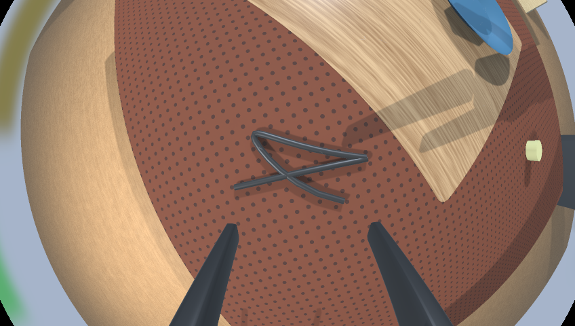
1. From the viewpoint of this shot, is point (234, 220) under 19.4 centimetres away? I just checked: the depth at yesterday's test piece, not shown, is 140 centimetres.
Yes
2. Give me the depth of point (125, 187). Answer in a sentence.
The depth at point (125, 187) is 90.5 centimetres.
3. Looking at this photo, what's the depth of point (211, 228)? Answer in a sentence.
The range from the camera to point (211, 228) is 16.4 centimetres.
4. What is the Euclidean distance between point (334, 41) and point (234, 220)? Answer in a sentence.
The Euclidean distance from point (334, 41) to point (234, 220) measures 17.9 centimetres.
